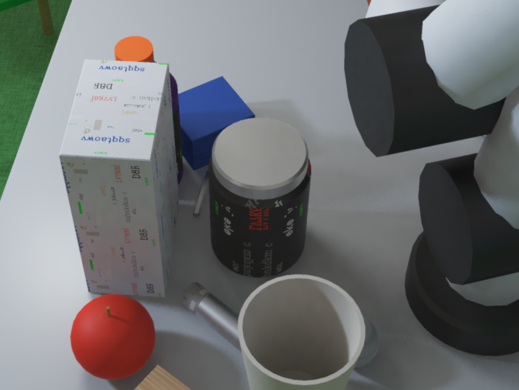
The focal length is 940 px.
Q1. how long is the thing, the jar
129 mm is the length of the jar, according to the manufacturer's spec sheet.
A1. It's 129 mm long.

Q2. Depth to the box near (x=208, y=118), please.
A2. 826 mm from the camera.

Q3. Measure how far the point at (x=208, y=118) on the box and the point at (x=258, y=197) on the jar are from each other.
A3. 161 mm

